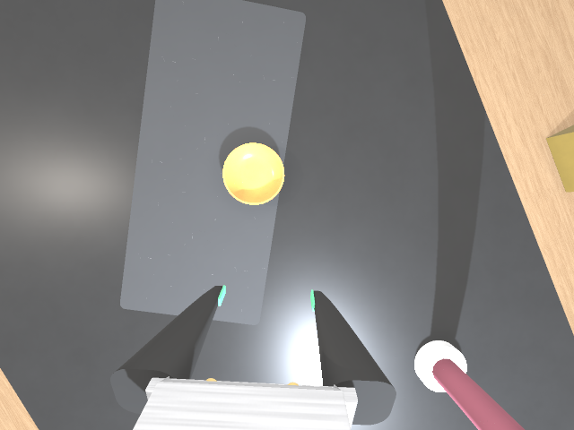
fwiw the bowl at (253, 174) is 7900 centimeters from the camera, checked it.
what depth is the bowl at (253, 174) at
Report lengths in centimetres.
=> 7900 centimeters can't be right. It looks like about 40.3 centimeters.
